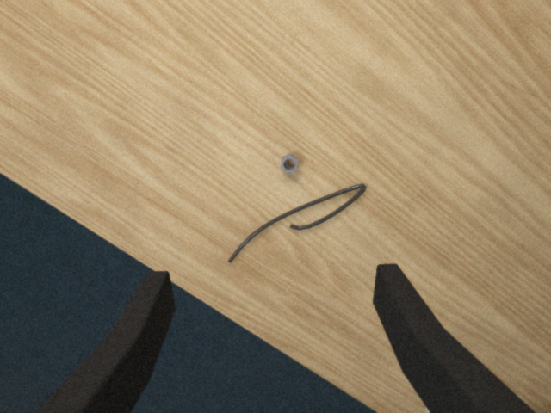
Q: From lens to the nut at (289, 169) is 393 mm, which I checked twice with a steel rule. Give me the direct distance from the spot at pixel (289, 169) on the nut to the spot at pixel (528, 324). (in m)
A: about 0.386m
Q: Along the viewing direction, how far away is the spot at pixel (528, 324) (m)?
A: about 0.455m
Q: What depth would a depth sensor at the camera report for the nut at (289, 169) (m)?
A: 0.393m
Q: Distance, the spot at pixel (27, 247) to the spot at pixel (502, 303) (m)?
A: about 1.701m
